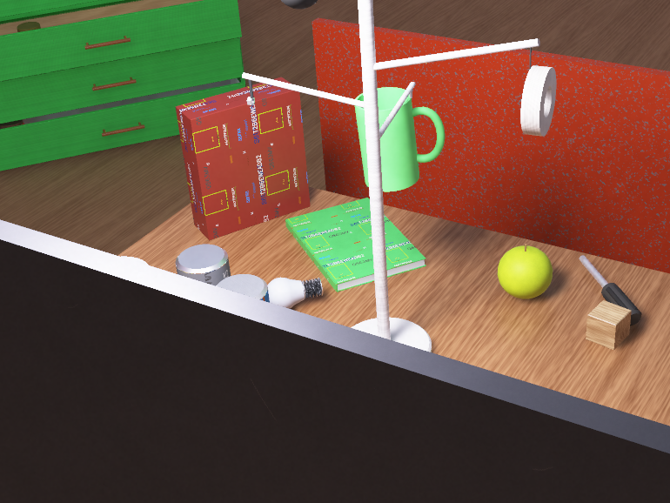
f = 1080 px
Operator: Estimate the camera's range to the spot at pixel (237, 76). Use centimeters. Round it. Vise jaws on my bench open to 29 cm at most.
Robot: Relative to the camera, the spot at pixel (237, 76) sits at a depth of 338 cm.
